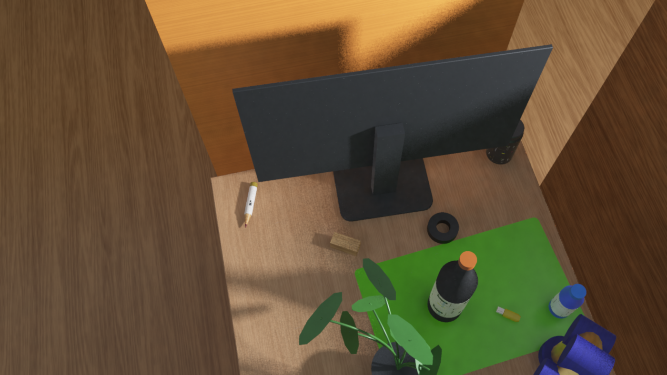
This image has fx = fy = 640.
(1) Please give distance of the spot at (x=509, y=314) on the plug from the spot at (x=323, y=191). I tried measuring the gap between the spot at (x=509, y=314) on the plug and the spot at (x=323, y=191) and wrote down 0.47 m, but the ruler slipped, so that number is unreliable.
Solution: 0.5 m
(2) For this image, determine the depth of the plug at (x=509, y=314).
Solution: 1.36 m
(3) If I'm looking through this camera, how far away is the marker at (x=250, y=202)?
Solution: 1.49 m
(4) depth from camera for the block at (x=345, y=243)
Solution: 1.42 m
